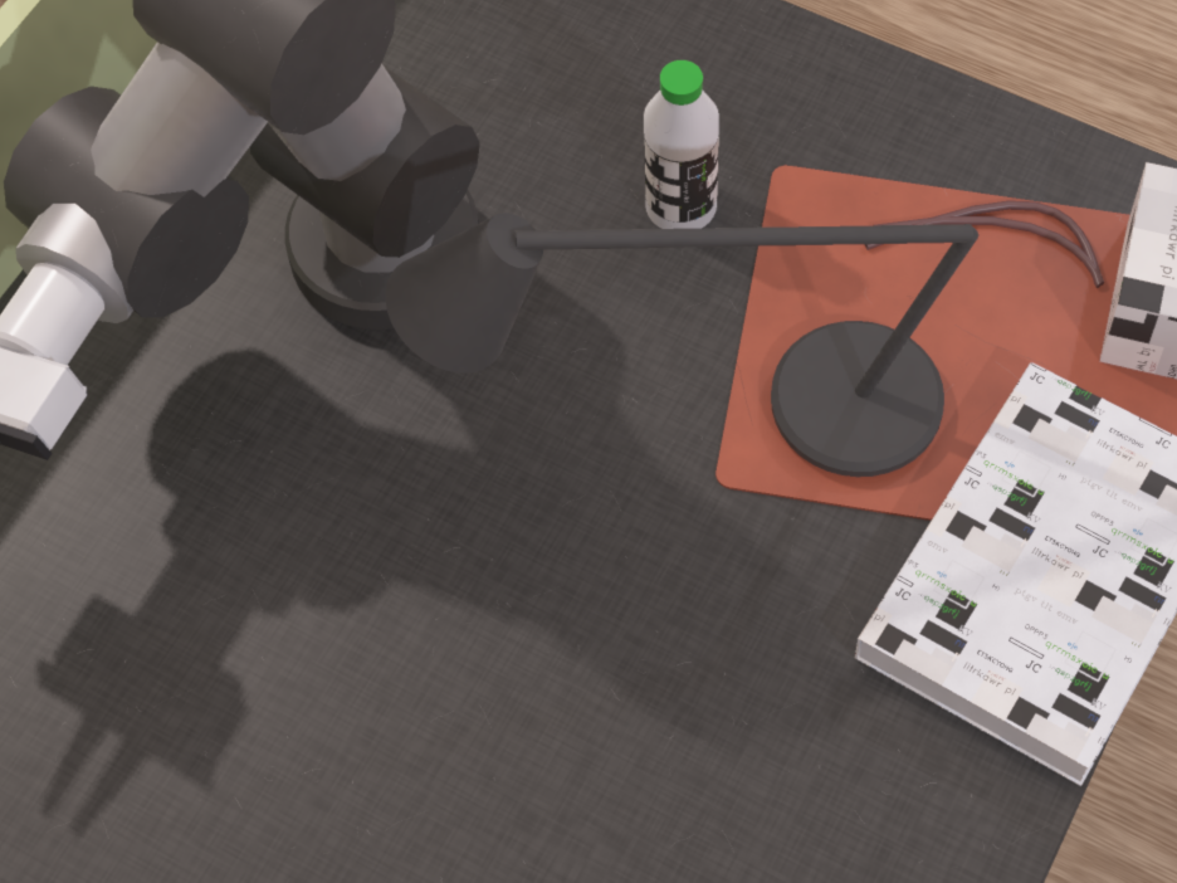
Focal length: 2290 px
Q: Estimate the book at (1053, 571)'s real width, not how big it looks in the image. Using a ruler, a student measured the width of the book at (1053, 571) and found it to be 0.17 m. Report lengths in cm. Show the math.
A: Actual span = 17.0 cm (given)
There's nothing to calculate: the width is 17.0 cm.
